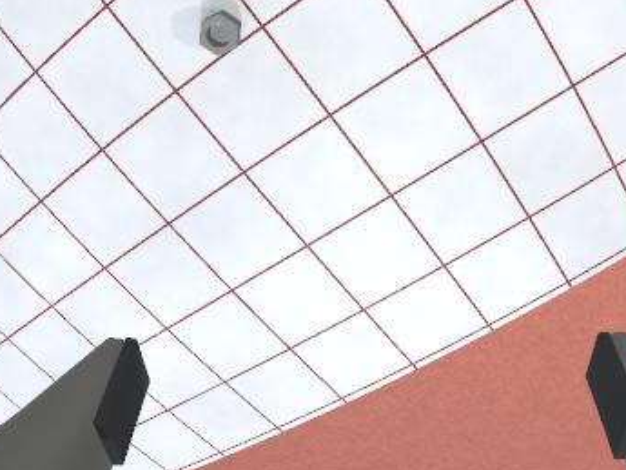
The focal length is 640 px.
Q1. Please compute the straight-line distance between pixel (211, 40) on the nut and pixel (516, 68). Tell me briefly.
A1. Approximately 11 cm.

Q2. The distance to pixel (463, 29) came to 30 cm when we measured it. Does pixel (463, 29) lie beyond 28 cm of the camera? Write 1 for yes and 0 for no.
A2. 1

